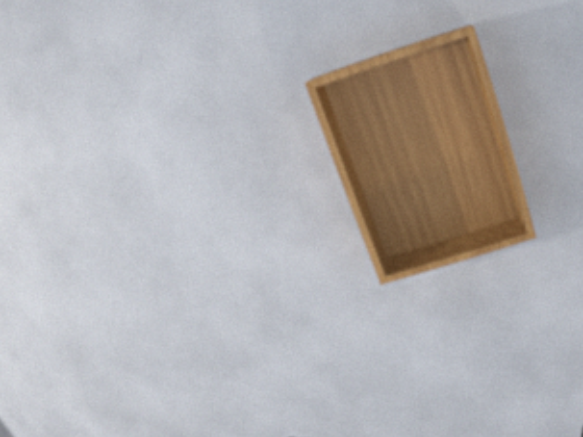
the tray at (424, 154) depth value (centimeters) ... 36.7
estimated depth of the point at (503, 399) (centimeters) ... 42.2
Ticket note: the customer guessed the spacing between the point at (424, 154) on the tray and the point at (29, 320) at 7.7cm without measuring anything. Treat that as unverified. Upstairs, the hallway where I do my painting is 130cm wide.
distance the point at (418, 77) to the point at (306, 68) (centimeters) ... 7.3
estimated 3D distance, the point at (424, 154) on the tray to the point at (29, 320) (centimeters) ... 38.2
